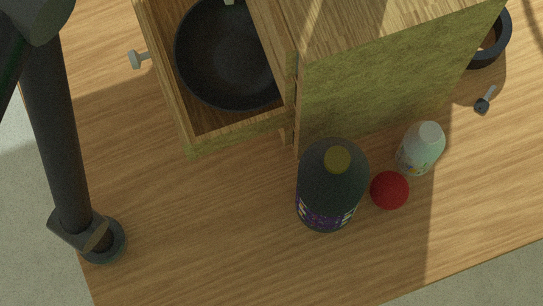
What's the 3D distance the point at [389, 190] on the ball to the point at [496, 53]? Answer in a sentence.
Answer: Between the point at [389, 190] on the ball and the point at [496, 53], the distance is 0.259 meters.
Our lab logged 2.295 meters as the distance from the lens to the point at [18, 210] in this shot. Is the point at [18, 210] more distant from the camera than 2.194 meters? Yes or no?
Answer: Yes
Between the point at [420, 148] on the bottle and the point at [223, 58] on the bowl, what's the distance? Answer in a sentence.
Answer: Measured in 3D, the distance from the point at [420, 148] on the bottle to the point at [223, 58] on the bowl is 0.319 meters.
